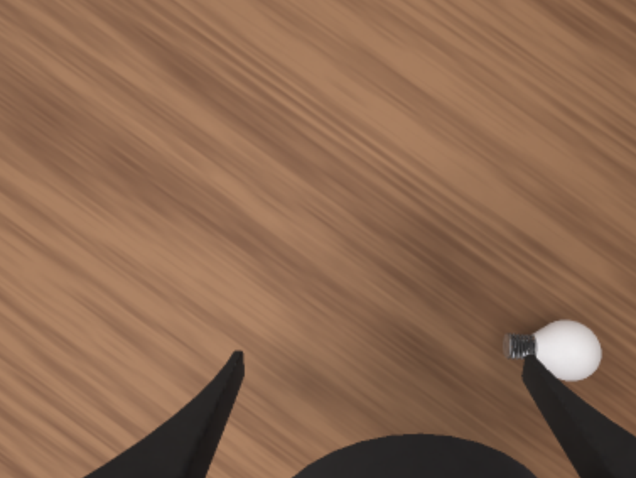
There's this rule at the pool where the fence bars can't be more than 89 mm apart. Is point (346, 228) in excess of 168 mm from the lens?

yep

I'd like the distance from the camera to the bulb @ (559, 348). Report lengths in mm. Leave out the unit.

174

